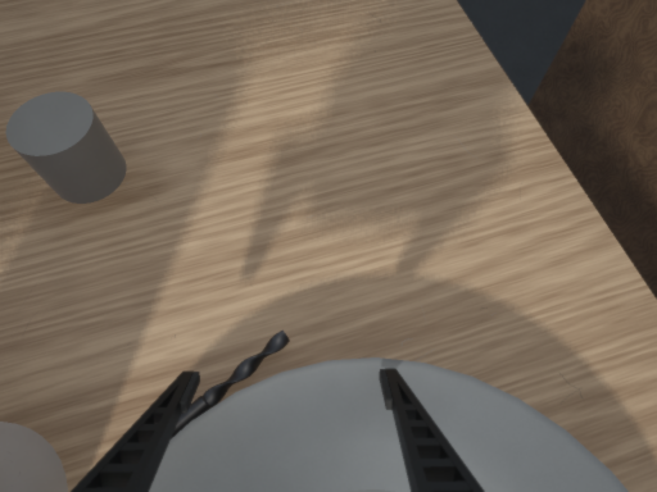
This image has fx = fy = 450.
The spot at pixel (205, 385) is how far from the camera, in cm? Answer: Approximately 17.8 cm.
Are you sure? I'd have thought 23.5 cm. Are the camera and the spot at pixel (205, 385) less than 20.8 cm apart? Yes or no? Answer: Yes.
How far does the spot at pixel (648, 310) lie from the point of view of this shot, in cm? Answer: Approximately 19.3 cm.
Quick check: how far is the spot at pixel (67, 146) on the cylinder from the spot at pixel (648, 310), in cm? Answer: Approximately 25.4 cm.
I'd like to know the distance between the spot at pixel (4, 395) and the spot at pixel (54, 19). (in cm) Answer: Approximately 22.3 cm.
